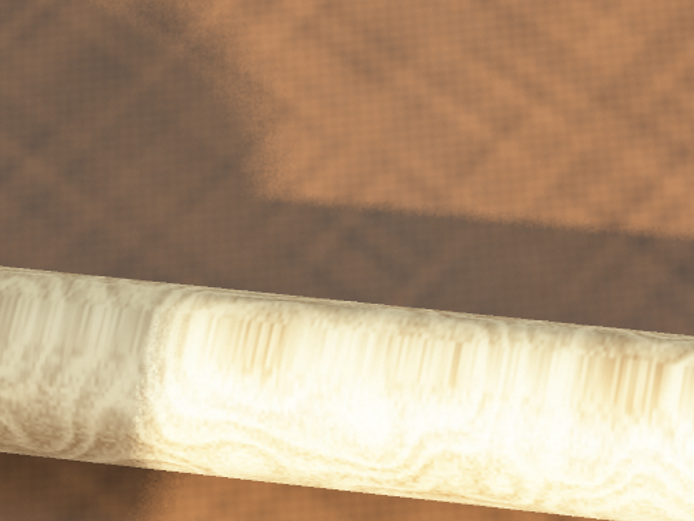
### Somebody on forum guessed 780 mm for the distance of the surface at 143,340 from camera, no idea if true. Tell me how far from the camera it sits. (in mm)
About 465 mm

